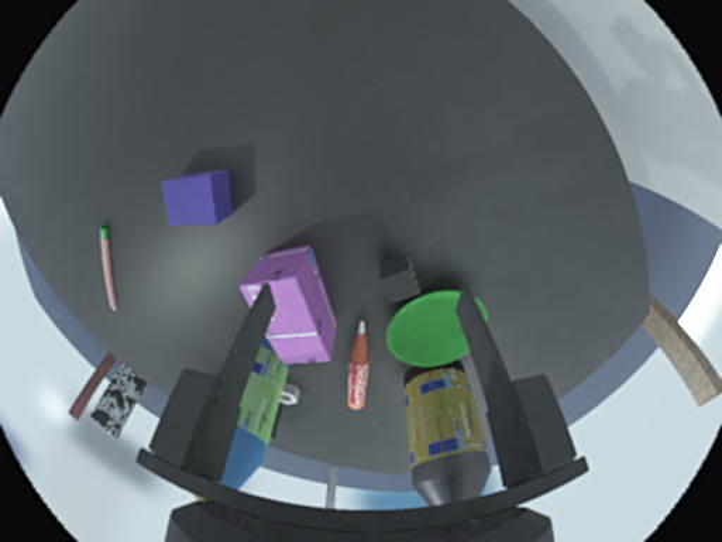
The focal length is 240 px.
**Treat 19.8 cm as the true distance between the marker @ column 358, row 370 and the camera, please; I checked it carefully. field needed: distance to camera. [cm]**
19.8 cm

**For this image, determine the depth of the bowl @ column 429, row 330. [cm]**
19 cm

